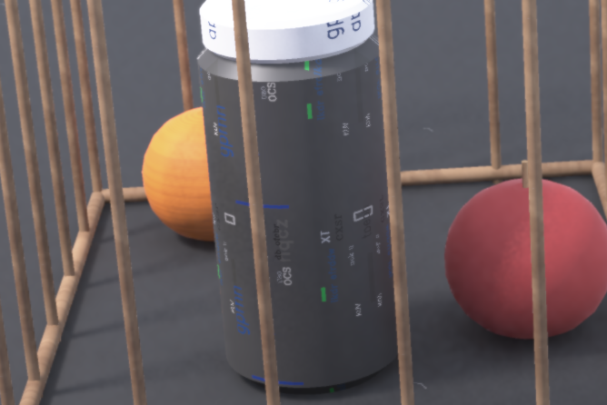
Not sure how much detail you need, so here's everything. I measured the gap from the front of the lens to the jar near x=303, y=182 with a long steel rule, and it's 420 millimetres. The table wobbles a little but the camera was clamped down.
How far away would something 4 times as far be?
1680 millimetres.
